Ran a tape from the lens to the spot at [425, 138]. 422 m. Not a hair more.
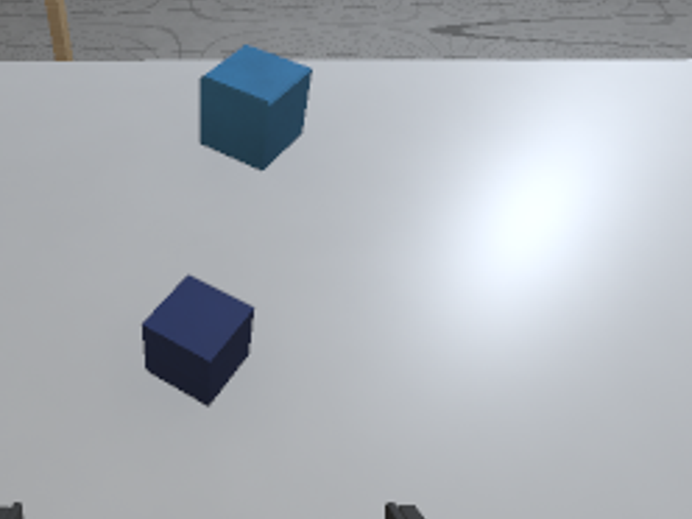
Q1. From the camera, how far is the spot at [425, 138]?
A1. About 422 mm, going by the photo. Is 422 m a typo?

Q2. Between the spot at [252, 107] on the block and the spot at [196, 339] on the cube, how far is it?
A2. 154 mm

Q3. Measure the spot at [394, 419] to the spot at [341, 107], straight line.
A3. 229 mm

